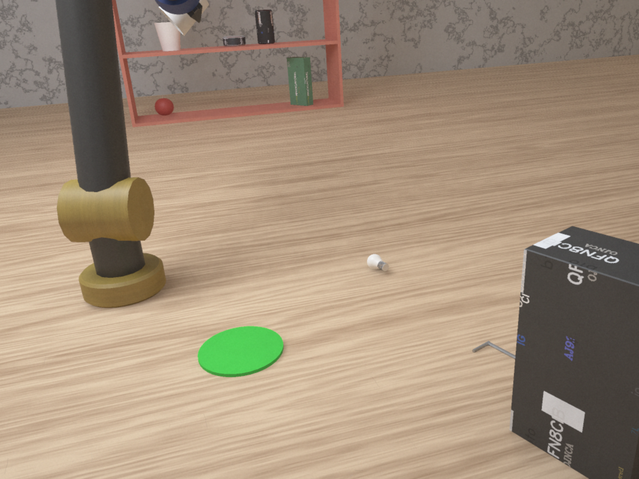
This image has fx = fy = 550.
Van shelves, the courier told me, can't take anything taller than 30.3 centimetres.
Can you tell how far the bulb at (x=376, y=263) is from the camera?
Its depth is about 78 centimetres.
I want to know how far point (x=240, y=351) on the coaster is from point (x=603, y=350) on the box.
About 37.4 centimetres.
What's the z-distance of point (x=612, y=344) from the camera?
Close to 37.3 centimetres.
